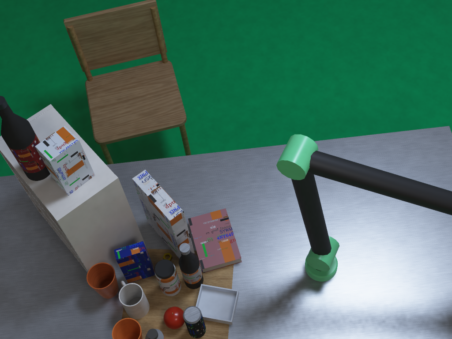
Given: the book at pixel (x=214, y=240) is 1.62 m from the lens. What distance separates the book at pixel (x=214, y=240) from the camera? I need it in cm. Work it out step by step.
Distance from the camera = 162.0 cm, as given
So the depth is 162.0 cm.
